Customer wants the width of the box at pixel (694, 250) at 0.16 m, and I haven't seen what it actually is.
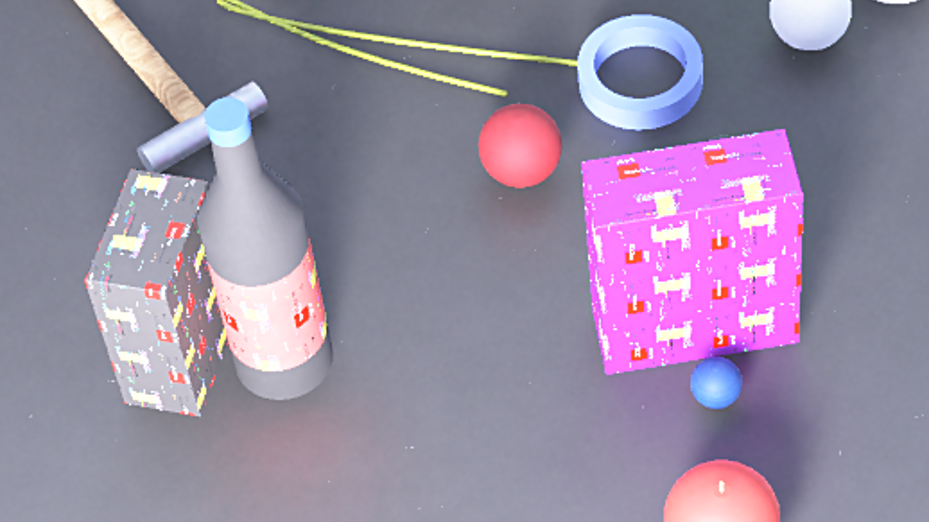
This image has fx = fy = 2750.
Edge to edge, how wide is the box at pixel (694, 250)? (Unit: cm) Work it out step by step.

Distance from the camera ~ 198.2 cm
Edges: (591, 268), (800, 234)
Size in pixels = sqrt((800 - 591)**2 + (268 - 234)**2) = 212 px
True size = distance from the camera * size in pixels / focal length = 198.2 * 212 / 2750 = 15.3 cm
